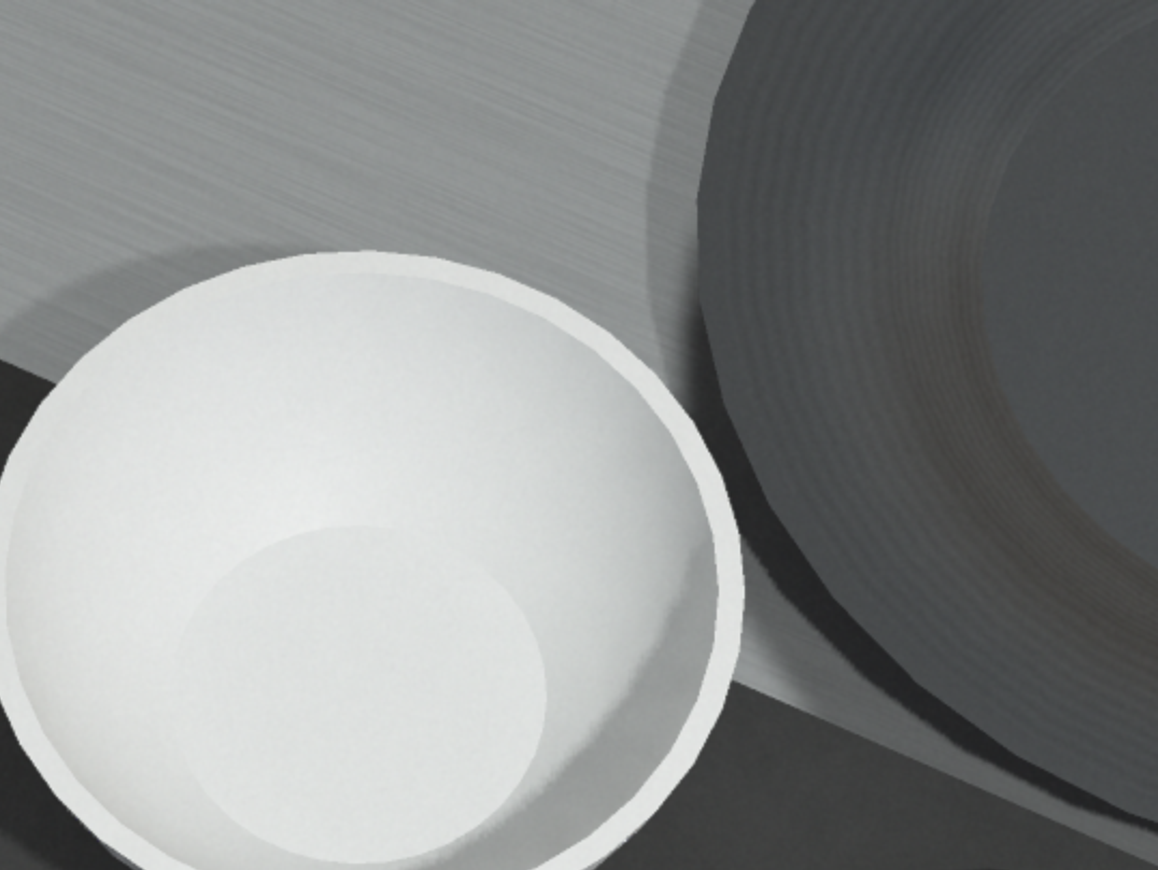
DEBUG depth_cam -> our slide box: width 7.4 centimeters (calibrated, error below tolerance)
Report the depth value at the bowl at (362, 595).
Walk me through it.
True size ≈ 8.8 cm
Endpoints: (108, 338), (616, 847)
Size in pixels = √((616 - 108)² + (847 - 338)²) = 719 px
Focal length ≈ 5170 px
Depth = focal length · true size / size in pixels = 5170 · 8.8 / 719 = 63.3 cm
